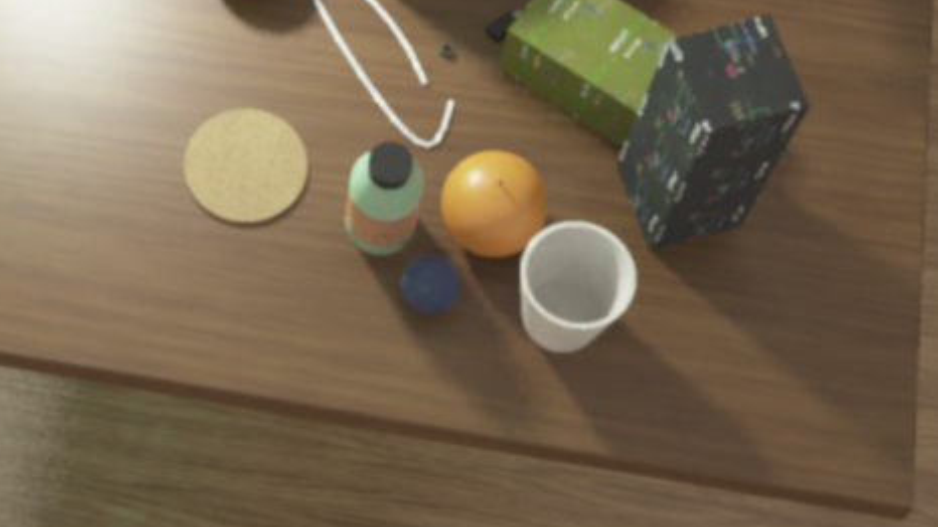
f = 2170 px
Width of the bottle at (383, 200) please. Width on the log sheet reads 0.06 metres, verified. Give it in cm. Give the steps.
Actual size = 6.0 cm (as stated)
So the width is 6.0 cm.
